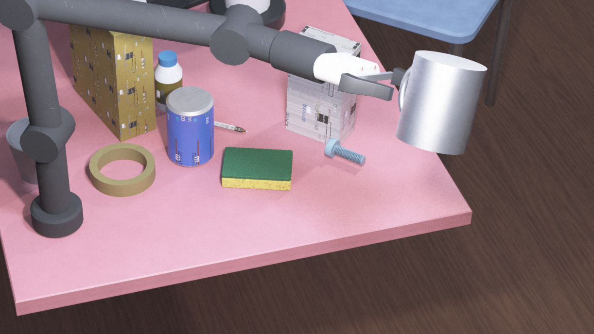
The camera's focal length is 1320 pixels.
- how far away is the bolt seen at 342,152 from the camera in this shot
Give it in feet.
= 7
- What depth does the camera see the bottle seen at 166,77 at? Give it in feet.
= 7
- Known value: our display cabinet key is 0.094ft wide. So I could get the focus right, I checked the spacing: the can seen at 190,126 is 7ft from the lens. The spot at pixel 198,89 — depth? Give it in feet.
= 7
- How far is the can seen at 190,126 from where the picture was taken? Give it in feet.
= 7
